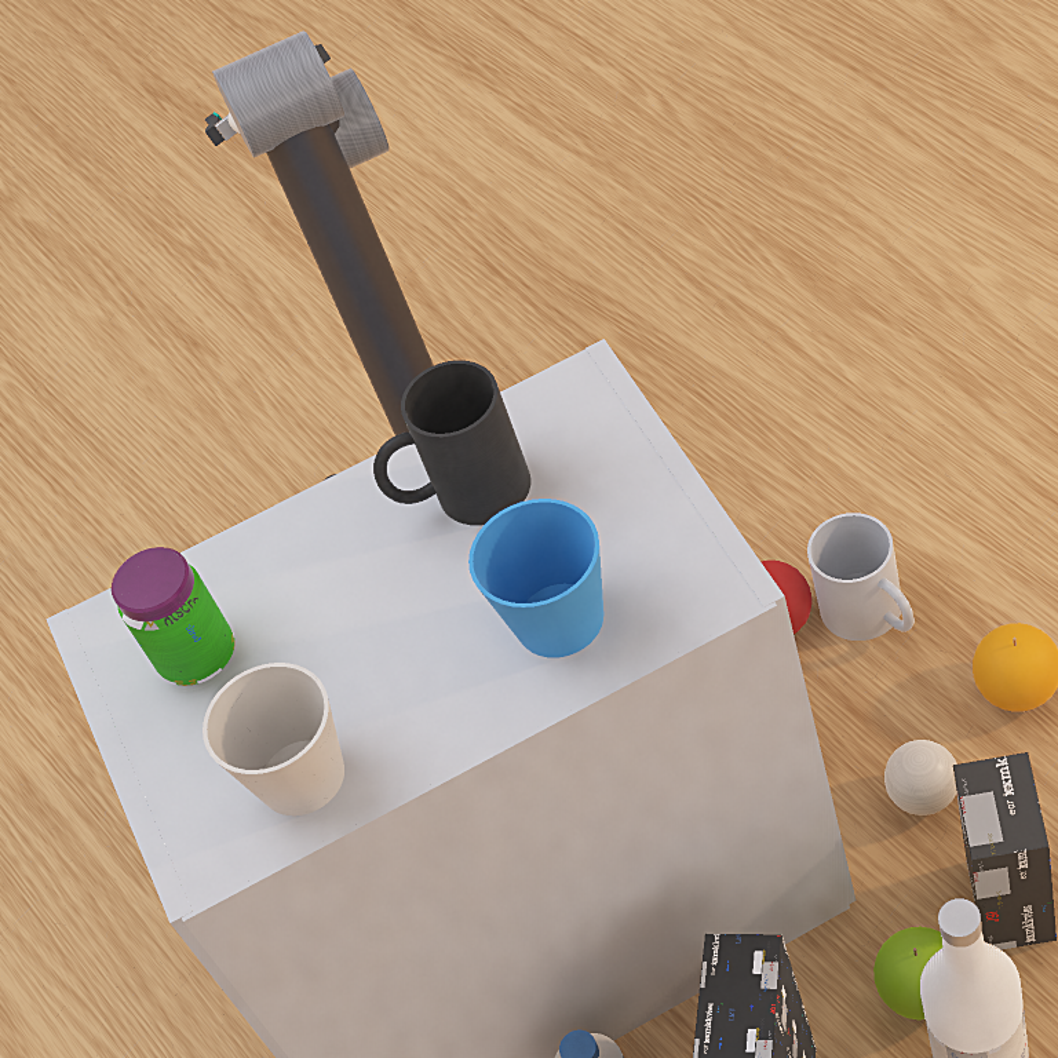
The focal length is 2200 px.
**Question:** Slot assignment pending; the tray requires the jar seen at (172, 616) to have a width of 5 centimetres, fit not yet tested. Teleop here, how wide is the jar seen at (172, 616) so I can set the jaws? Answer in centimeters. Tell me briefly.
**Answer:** About 6 centimetres.

